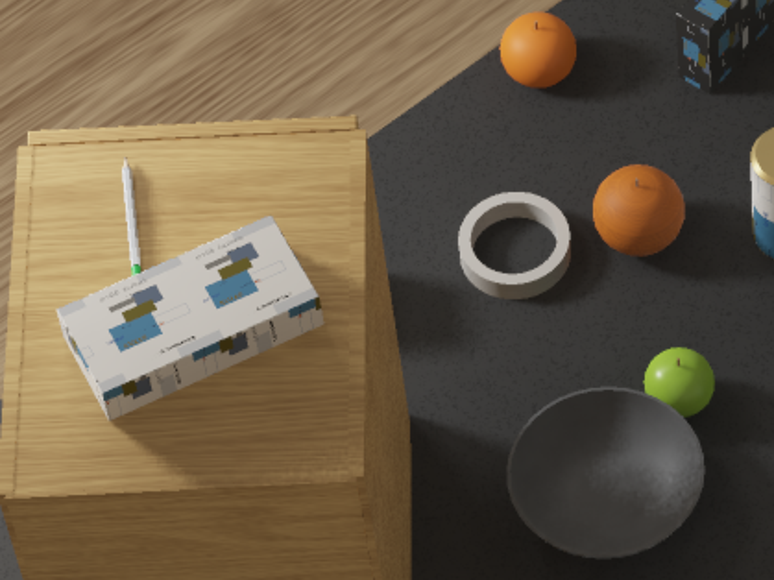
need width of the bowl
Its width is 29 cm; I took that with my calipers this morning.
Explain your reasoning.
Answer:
Physical size ≈ 29.0 cm (given)
Answer: 29.0 cm
